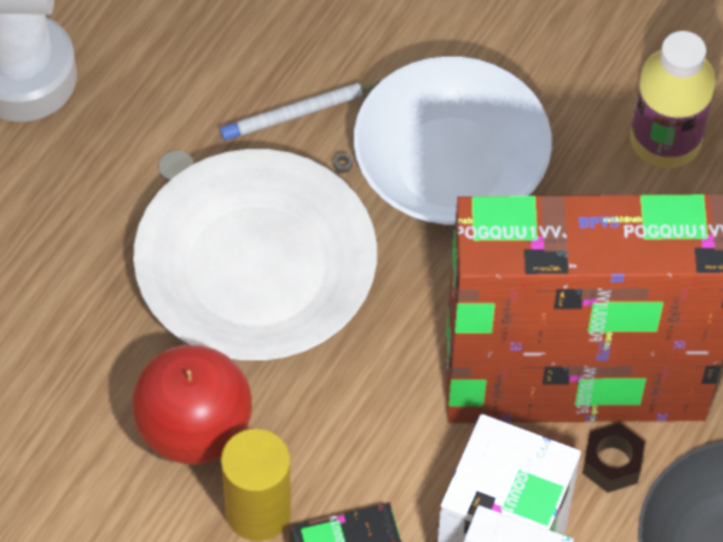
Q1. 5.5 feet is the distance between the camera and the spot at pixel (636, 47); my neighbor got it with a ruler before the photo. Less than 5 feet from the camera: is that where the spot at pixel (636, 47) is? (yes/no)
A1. no

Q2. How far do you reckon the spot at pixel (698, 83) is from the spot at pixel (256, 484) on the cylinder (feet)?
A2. The segment joining the spot at pixel (256, 484) on the cylinder and the spot at pixel (698, 83) has a length of 1.2 feet.

